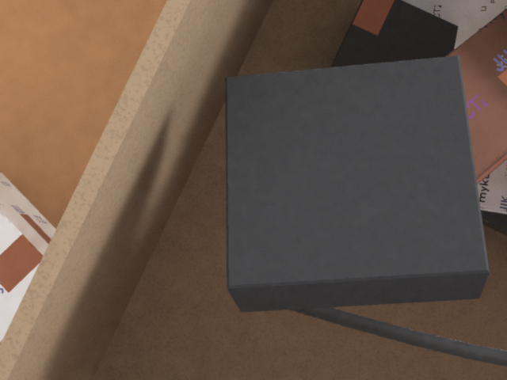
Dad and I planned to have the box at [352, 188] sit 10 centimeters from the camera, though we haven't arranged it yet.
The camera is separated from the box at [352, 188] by 27.1 centimeters.
